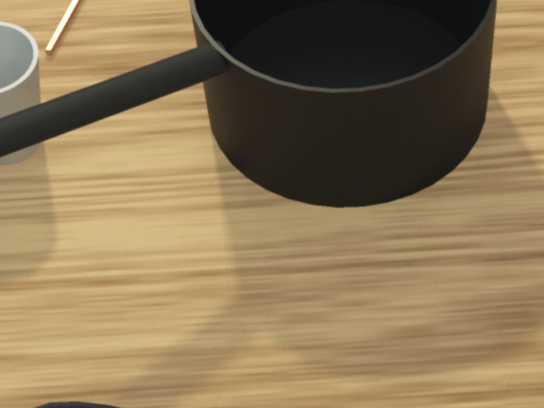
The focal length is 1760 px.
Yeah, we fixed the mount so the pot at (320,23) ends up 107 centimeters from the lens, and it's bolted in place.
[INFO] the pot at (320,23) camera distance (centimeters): 107
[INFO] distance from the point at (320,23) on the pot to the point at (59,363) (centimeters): 27.9
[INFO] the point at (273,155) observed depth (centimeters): 96.3
